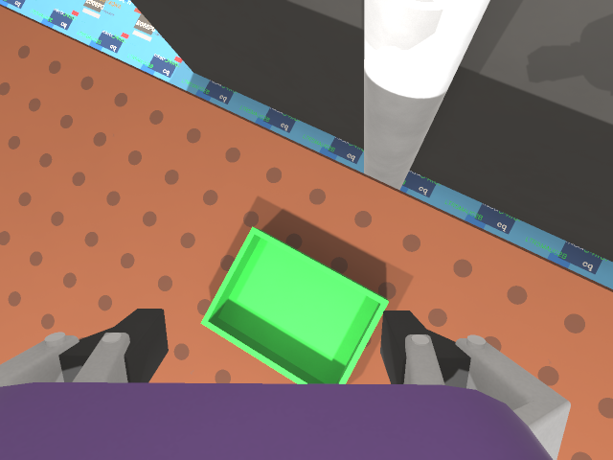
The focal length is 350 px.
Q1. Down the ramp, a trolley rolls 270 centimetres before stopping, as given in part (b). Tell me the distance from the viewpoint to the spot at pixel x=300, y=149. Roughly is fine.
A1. 24 centimetres

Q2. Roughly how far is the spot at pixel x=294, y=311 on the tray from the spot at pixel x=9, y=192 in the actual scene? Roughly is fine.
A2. 24 centimetres

